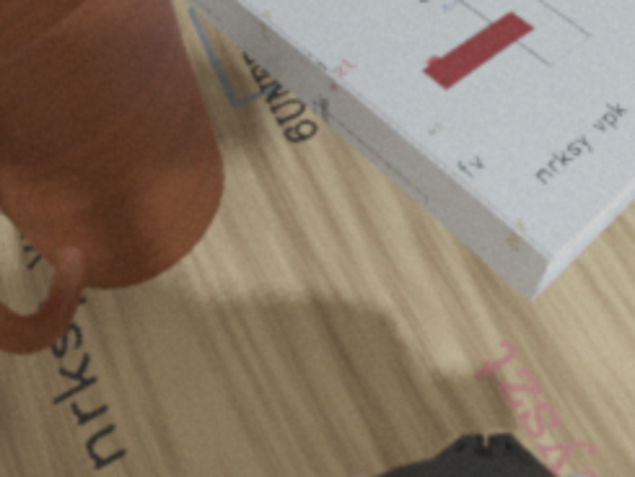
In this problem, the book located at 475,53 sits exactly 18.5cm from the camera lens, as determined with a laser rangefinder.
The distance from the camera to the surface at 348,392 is 17.1cm.
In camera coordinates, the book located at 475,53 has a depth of 18.5cm.
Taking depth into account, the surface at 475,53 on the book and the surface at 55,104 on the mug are 11.3cm apart.
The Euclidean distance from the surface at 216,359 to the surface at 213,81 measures 9.4cm.
